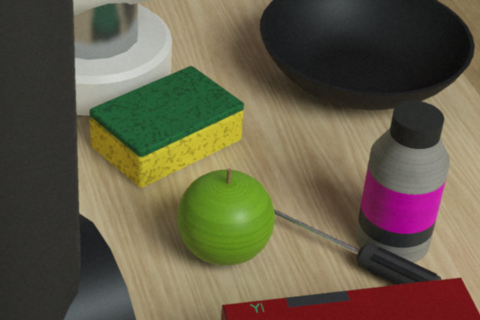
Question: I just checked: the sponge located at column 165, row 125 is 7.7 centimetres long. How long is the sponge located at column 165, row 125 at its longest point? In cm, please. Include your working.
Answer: True span ≈ 7.7 cm (given)
So the length is 7.7 cm.
